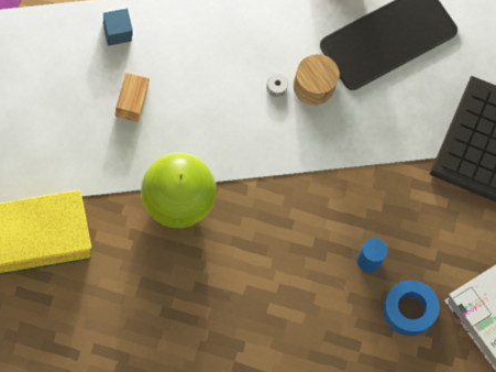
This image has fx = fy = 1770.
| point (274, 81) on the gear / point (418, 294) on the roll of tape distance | 0.3 metres |
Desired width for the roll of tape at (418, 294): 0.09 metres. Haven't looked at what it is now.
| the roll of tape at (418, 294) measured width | 0.06 metres |
